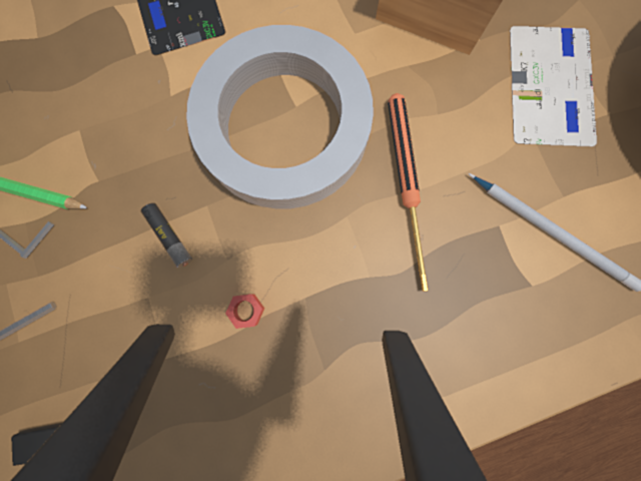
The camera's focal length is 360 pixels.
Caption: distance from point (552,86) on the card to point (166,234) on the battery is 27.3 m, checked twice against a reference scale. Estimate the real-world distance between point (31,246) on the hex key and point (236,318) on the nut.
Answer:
Around 14.1cm
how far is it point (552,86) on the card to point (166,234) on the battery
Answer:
I think there's been a mix-up: it looks like 27.3cm, not 27.3 m.
